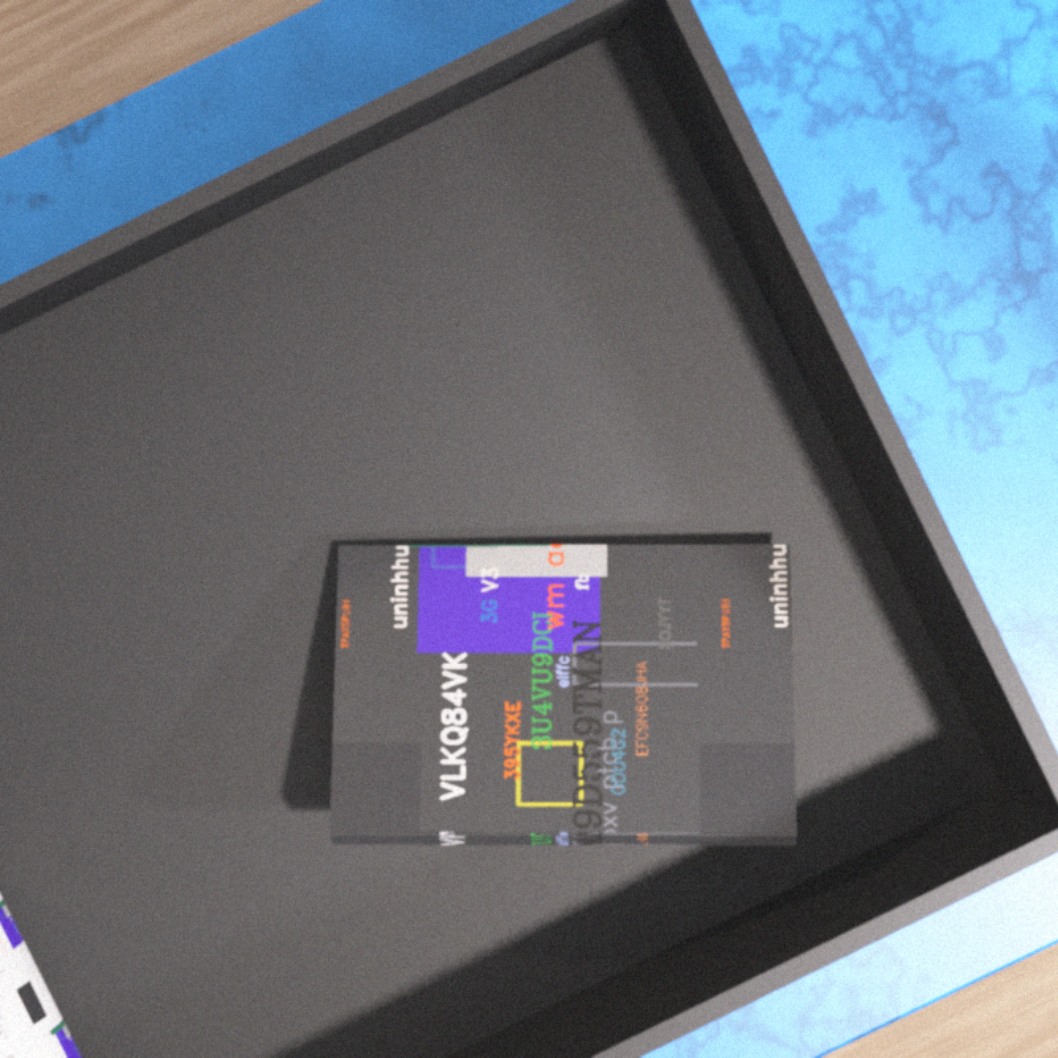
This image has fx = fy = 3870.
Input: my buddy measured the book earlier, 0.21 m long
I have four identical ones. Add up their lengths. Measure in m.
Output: That comes to 0.84 m.
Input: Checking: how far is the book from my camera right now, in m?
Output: 1.78 m.
